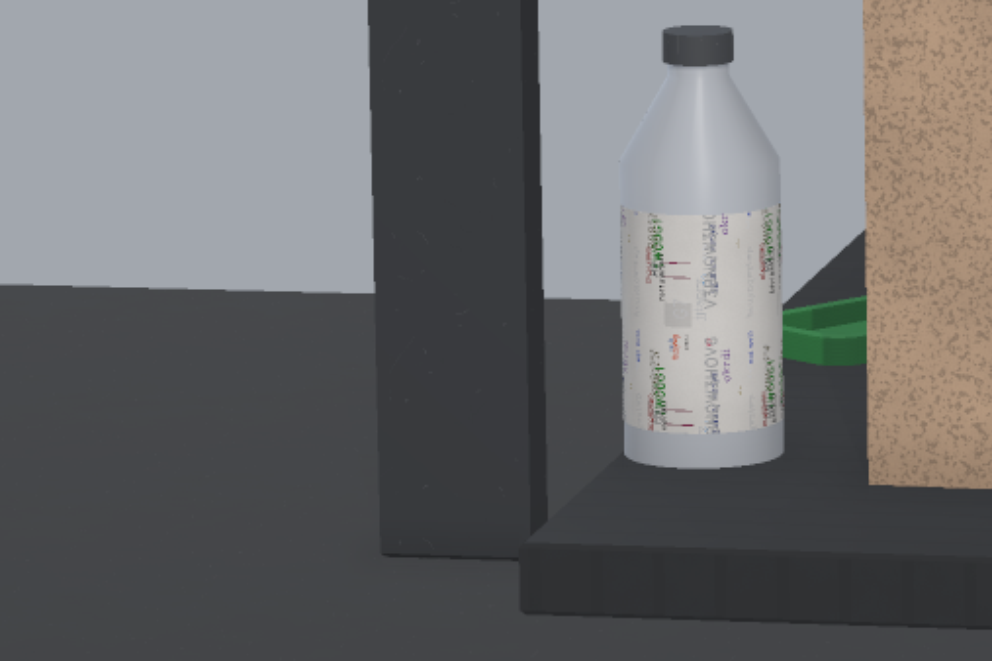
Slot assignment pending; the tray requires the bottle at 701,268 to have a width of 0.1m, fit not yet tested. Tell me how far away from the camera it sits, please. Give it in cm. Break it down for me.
True span ~ 6.7 cm
Edge pixels: (620, 248), (779, 246)
Apparent span = sqrt((779 - 620)**2 + (248 - 246)**2) = 159 px
Focal length ~ 7720 px
Distance from the camera = focal length * true span / apparent span = 7720 * 6.7 / 159 = 325.3 cm
